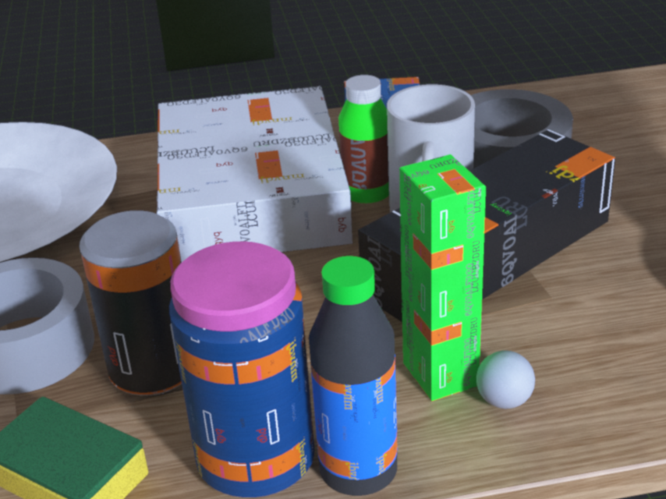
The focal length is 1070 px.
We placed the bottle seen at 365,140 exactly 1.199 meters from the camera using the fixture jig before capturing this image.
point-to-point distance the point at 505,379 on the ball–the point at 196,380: 0.276 meters
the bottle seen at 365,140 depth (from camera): 1.199 meters
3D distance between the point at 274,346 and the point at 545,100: 0.641 meters
